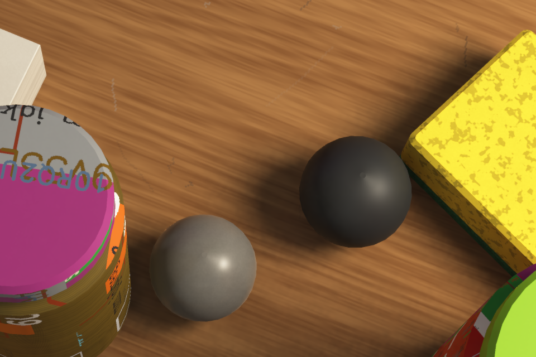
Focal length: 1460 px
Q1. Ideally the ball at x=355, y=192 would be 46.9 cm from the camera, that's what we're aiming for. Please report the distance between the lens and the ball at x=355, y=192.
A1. 53.4 cm

